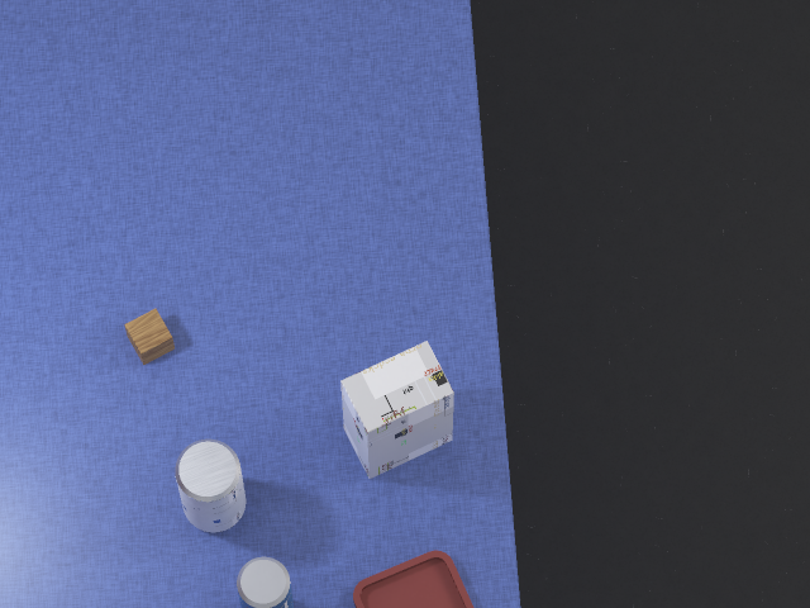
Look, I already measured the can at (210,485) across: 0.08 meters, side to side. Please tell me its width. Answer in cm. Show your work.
Actual size = 8.0 cm (given)
There's nothing to calculate: the width is 8.0 cm.
